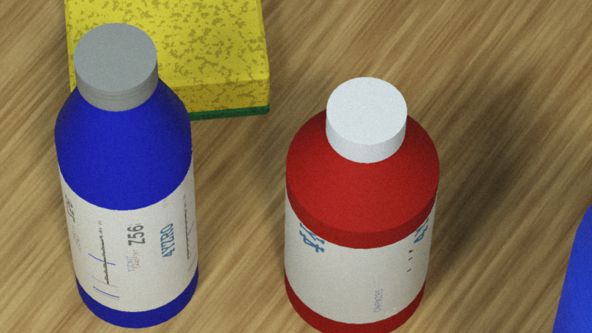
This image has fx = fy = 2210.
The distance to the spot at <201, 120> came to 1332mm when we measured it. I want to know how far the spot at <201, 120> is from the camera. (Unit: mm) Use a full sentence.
Seen from the camera, the spot at <201, 120> lies at a depth of 1332mm.
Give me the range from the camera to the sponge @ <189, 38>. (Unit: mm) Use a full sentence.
Along the camera's viewing axis, the sponge @ <189, 38> is 1313mm out.
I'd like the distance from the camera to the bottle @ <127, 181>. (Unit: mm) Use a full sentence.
The camera depth at the bottle @ <127, 181> is 1126mm.
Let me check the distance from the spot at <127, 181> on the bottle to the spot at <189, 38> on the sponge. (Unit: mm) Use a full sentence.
The vector from the spot at <127, 181> on the bottle to the spot at <189, 38> on the sponge has a length of 207mm.
